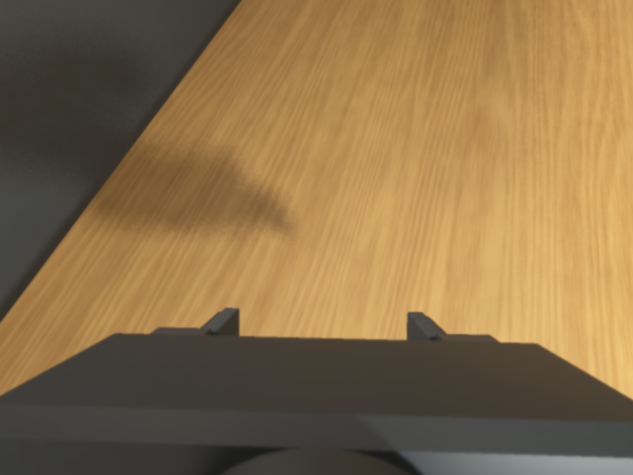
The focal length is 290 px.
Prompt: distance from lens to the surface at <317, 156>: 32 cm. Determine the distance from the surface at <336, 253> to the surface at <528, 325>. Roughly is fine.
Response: Around 16 cm

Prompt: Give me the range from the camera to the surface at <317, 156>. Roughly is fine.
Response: 32 cm

